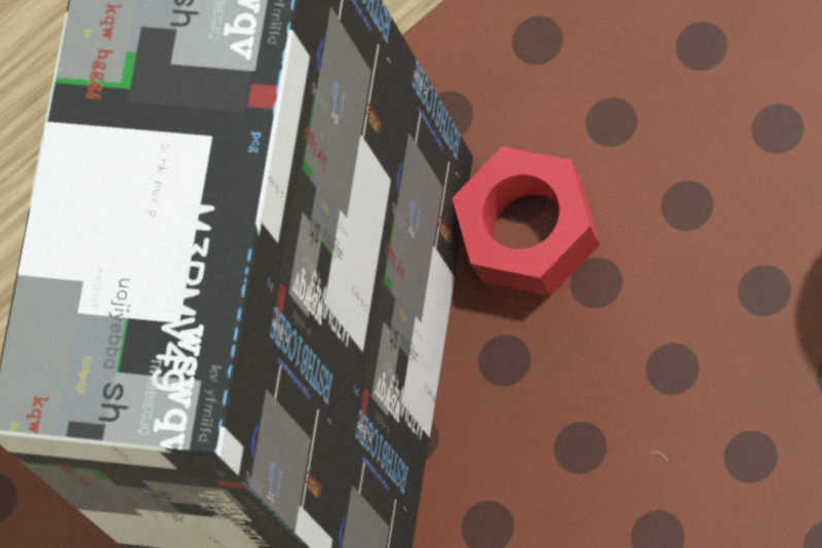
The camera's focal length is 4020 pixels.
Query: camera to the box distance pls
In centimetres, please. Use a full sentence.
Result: The box has a depth from the camera of 102.4 cm.
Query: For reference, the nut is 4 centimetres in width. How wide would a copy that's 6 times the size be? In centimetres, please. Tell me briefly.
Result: It works out to 24 cm.
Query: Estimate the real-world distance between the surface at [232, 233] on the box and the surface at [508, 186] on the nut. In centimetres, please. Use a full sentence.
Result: As the crow flies, the surface at [232, 233] on the box to the surface at [508, 186] on the nut is 23.2 cm.
